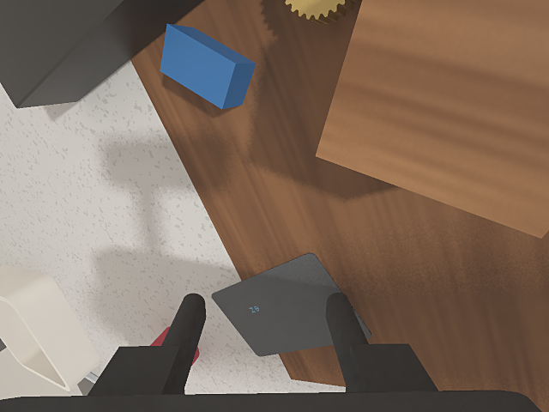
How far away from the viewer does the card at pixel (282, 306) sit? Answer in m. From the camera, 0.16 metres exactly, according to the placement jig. 0.16 metres
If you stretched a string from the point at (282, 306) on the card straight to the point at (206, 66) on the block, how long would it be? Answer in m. 0.126 metres
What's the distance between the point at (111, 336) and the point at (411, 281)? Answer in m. 0.301 metres
